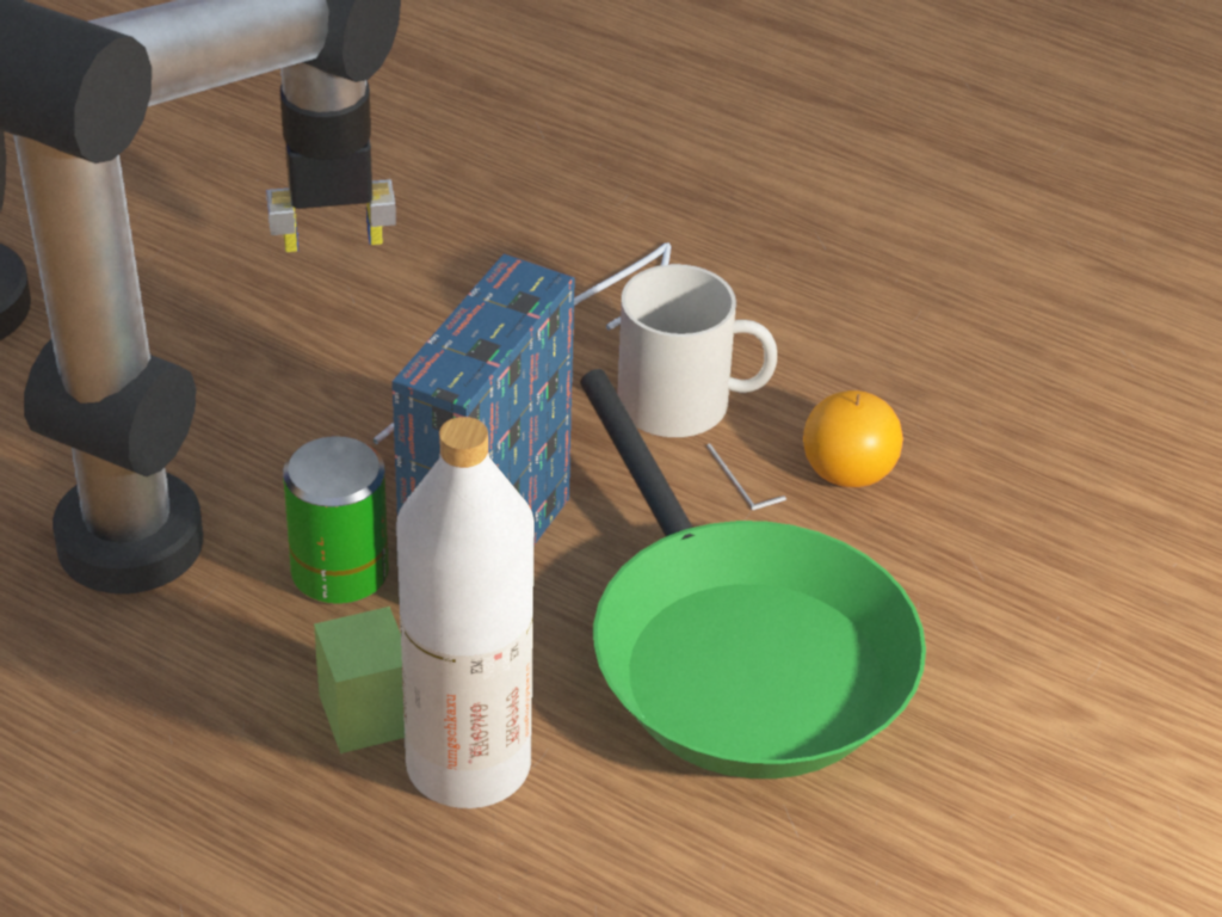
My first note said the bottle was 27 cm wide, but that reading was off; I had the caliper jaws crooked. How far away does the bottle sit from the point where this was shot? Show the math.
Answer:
True size ~ 8.6 cm
Opposite edges: (400, 612), (531, 612)
Apparent size = 531 - 400 = 131 px
Focal length ~ 2500 px
Depth = focal length * true size / apparent size = 2500 * 8.6 / 131 = 164.1 cm
